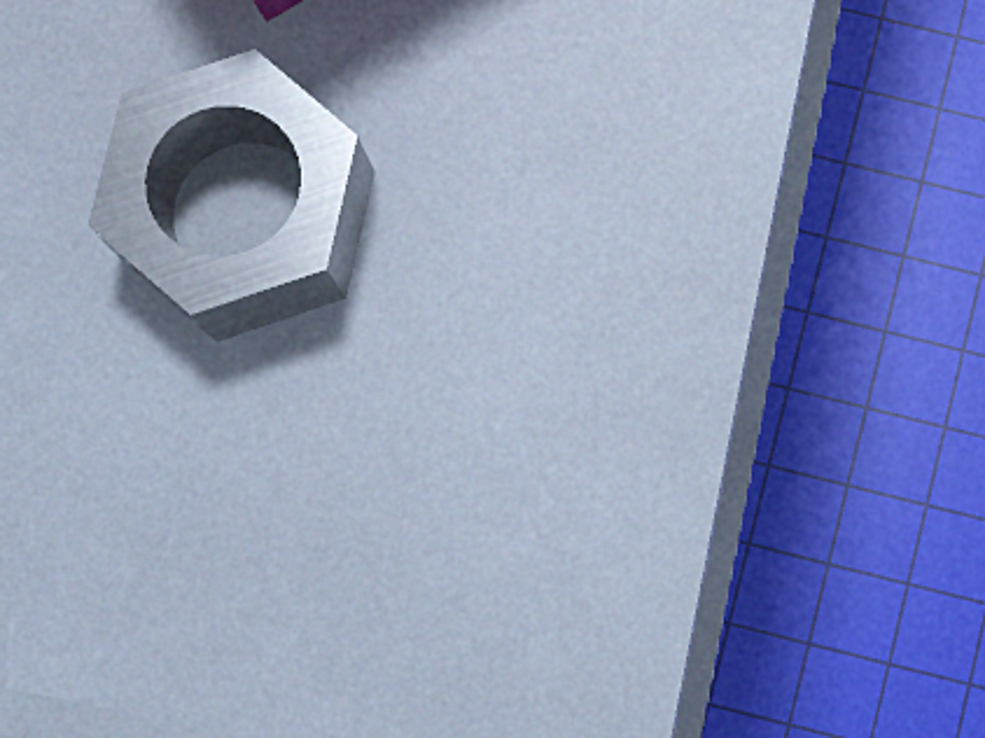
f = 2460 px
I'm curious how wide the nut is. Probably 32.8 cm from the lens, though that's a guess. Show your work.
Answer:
Distance: about 39.5 cm
Edge pixels: (121, 95), (347, 291)
Span in the image = sqrt((347 - 121)^2 + (291 - 95)^2) = 299 px
True span = distance * span in the image / focal length = 39.5 * 299 / 2460 = 4.8 cm
